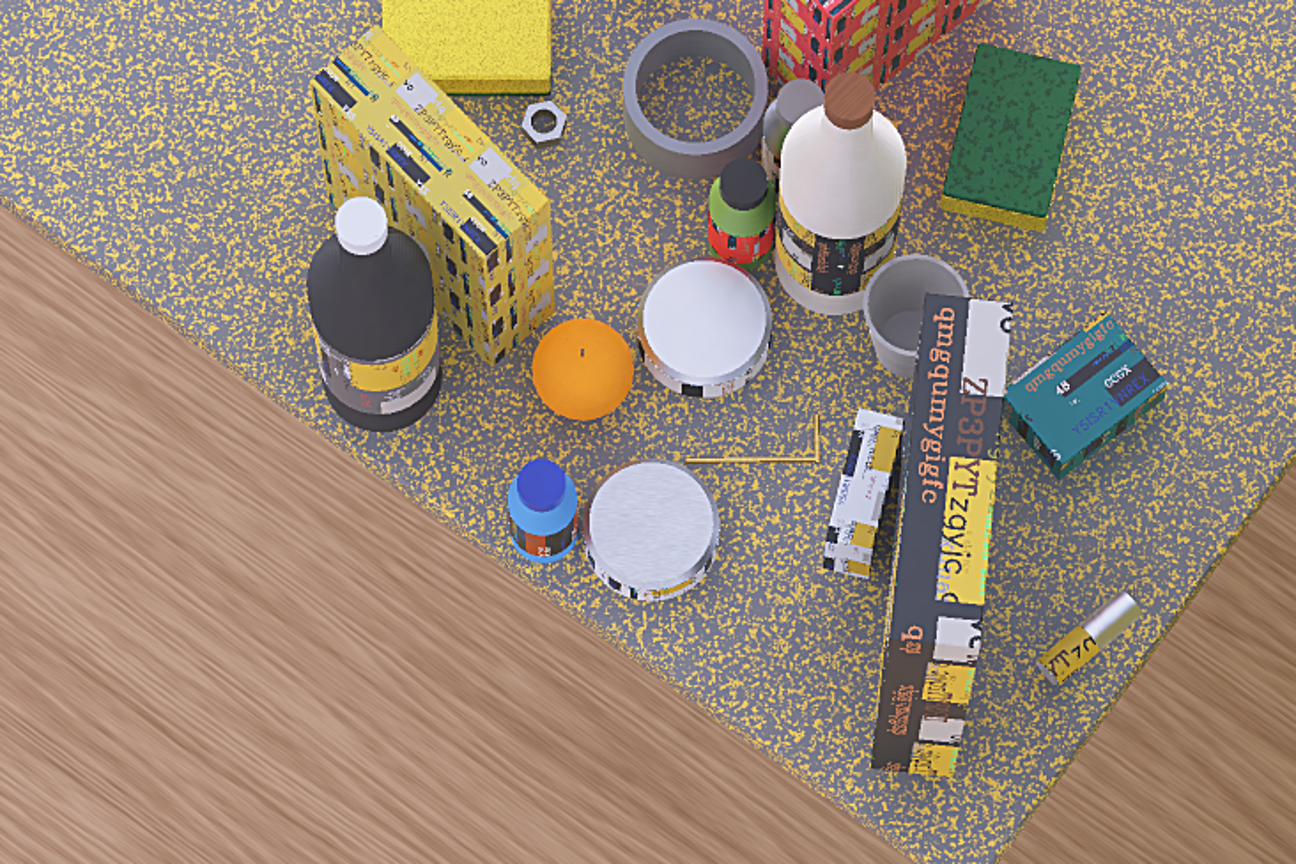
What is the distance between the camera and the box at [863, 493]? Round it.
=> Approximately 370 cm.
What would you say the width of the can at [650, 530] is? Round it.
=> roughly 8 cm
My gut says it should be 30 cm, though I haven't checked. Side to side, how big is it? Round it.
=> Close to 8 cm.
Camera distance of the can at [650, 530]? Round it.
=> Close to 373 cm.
